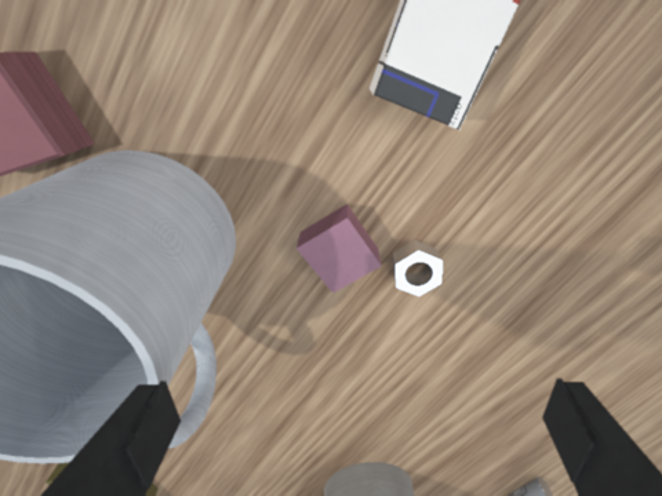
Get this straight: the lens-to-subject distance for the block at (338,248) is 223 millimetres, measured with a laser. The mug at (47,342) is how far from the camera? 211 millimetres
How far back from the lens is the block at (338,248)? 223 millimetres
